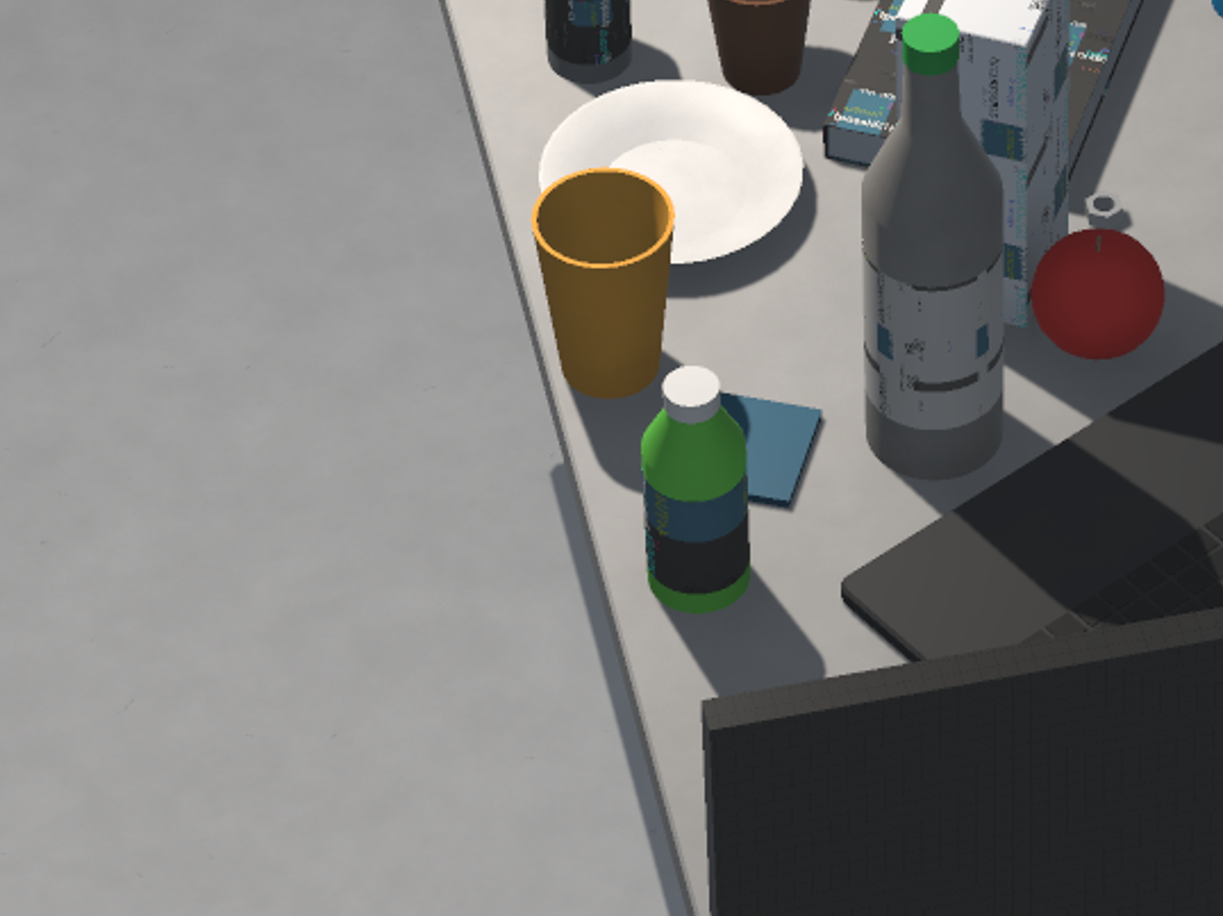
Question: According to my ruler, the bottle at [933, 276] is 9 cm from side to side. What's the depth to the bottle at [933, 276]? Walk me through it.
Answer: True size ≈ 9.0 cm (from the question)
Edges: (862, 247), (1000, 245)
Size in pixels = √((1000 − 862)² + (247 − 245)²) = 138 px
Focal length ≈ 7730 px
Depth = focal length × true size ÷ size in pixels = 7730 × 9.0 ÷ 138 = 504.1 cm
